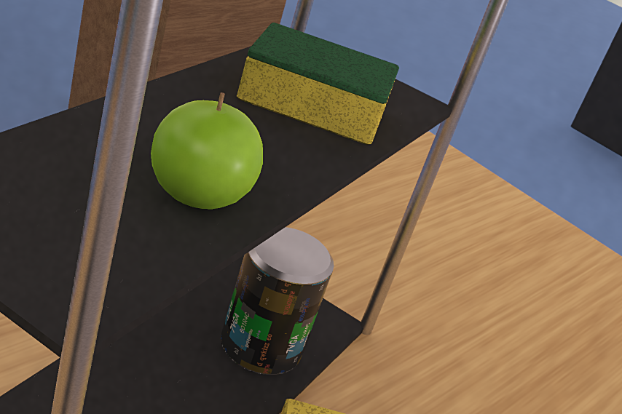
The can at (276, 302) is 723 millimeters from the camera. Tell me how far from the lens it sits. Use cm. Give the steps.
Depth = 72.3 cm (given)
Answer: 72.3 cm
